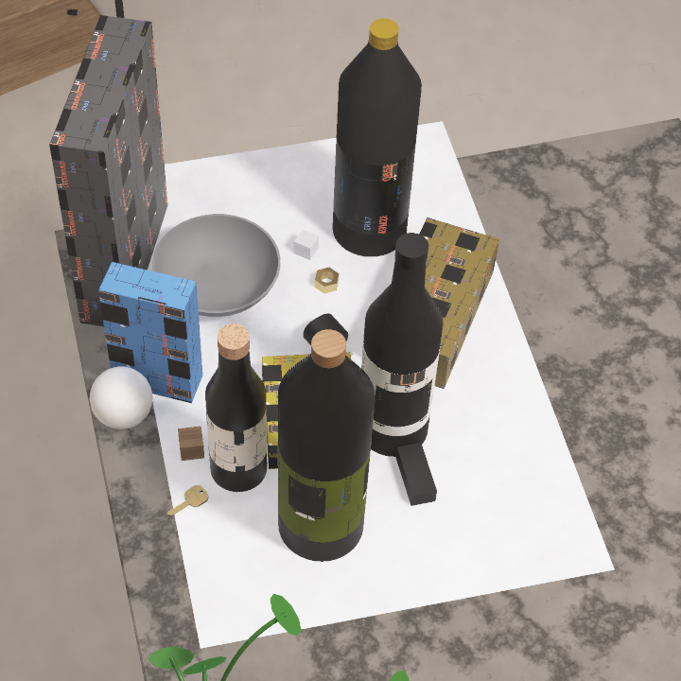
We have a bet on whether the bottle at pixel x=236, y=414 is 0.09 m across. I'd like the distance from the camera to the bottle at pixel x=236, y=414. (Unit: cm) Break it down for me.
True span ≈ 5.8 cm
Endpoints: (206, 407), (266, 407)
Span in pixels = 266 - 206 = 60 px
Focal length ≈ 1520 px
Distance = focal length × true span / span in pixels = 1520 × 5.8 / 60 = 146.9 cm
